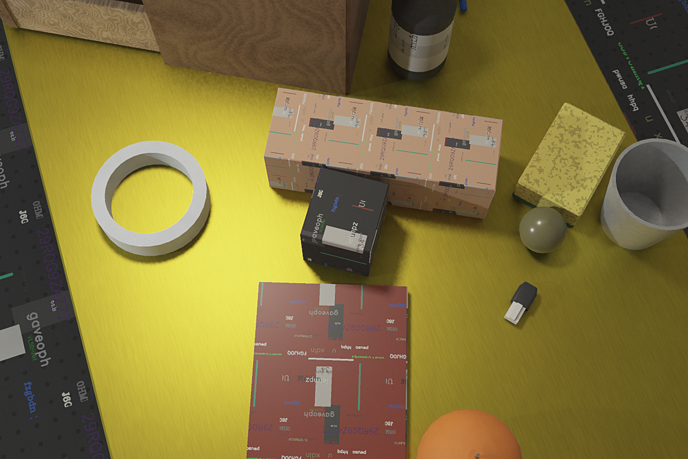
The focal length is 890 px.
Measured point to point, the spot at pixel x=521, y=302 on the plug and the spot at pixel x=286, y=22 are 30.3 centimeters apart.
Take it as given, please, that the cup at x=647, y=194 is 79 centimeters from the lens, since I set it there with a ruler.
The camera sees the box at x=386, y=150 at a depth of 74.1 centimeters.
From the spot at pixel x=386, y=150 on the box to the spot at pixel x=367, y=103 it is 4.6 centimeters.
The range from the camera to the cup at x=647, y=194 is 79 centimeters.
